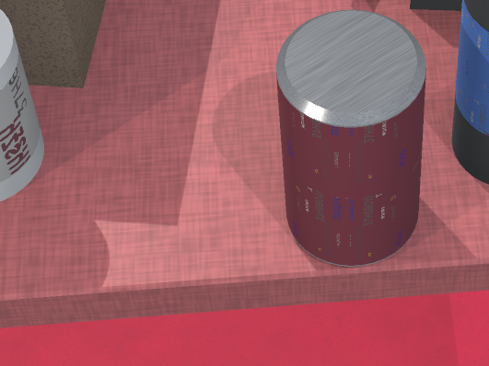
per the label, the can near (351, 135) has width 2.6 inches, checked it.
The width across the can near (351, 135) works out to 2.6 inches.
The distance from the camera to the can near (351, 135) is 25.8 inches.
